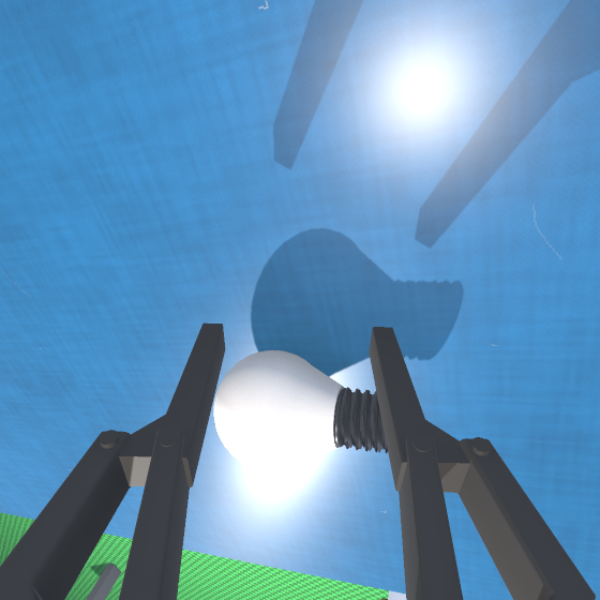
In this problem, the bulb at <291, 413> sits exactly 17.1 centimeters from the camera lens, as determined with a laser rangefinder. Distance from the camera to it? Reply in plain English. It's 17.1 centimeters away.
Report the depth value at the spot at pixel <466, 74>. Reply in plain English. That's 12.6 centimeters.
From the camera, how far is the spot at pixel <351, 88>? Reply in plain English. Depth: 13.7 centimeters.
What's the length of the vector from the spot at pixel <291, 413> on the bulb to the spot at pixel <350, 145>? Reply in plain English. It comes to 10.4 centimeters.
